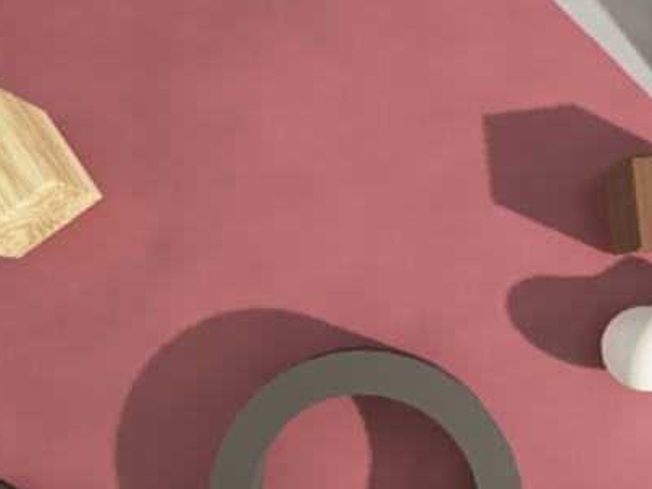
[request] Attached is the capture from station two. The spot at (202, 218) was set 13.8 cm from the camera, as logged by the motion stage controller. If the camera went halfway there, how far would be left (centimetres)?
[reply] It works out to 6.9 cm.
